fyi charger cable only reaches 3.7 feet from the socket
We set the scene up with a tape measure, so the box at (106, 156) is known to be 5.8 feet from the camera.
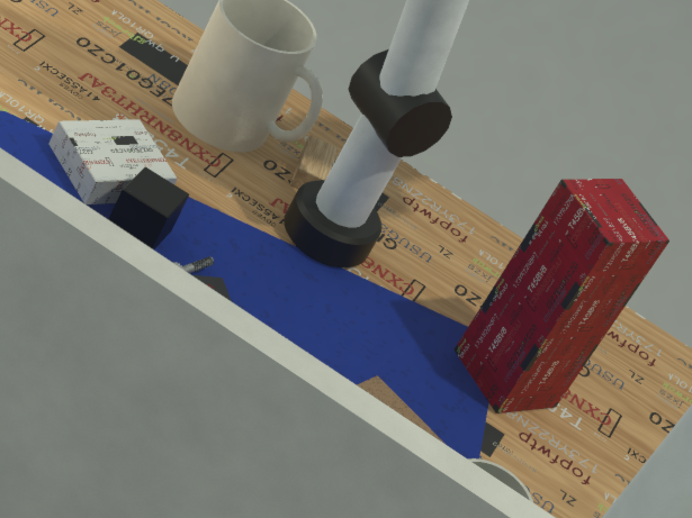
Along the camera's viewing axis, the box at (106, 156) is 5.8 feet out.
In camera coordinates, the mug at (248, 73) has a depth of 6 feet.
